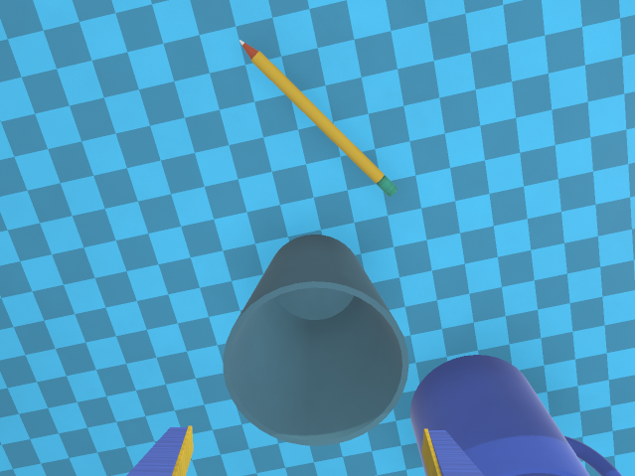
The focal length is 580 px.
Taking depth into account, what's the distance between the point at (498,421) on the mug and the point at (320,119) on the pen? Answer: 7.8 in
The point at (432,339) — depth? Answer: 15.2 in
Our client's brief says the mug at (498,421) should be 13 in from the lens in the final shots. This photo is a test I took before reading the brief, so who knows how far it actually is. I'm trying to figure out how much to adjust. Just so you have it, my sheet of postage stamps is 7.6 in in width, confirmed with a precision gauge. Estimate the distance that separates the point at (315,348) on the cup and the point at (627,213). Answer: 8.3 in
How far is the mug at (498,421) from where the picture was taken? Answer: 12.7 in
